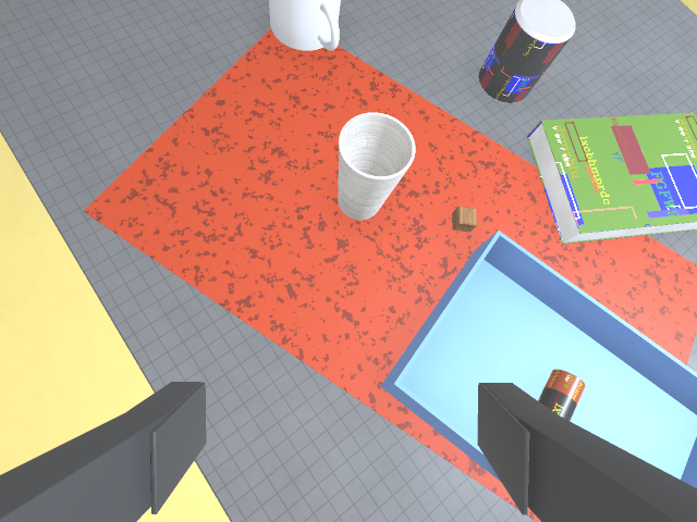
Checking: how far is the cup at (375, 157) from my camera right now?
452 millimetres

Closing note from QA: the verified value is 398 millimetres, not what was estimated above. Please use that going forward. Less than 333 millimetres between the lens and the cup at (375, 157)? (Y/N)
N

